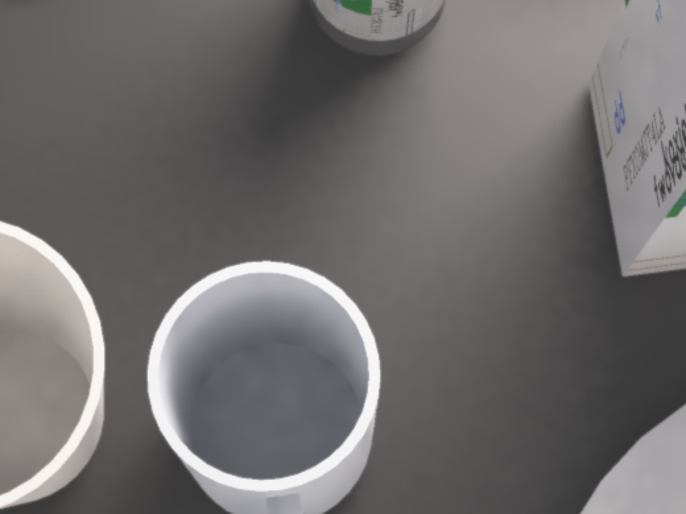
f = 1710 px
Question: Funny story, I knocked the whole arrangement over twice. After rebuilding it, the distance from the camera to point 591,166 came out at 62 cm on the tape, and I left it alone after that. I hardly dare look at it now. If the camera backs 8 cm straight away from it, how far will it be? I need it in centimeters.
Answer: 70 cm

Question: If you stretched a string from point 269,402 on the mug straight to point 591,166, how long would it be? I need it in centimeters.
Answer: 14 cm

